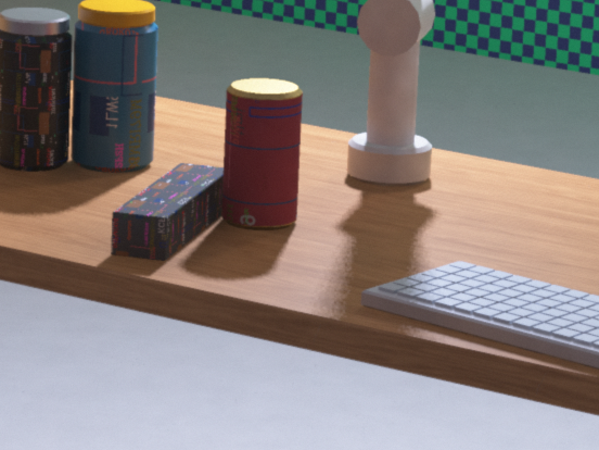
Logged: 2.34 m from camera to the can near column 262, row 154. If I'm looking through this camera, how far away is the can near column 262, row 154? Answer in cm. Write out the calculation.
Distance from the camera ≈ 234.0 cm (from the question)
Answer: 234.0 cm
